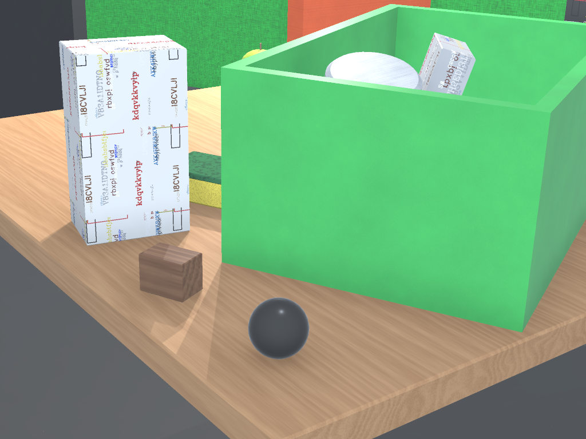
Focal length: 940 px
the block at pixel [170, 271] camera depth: 73.2 cm
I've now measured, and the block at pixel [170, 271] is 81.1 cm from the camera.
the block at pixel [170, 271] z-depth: 81.1 cm
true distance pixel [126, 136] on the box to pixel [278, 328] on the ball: 29.5 cm
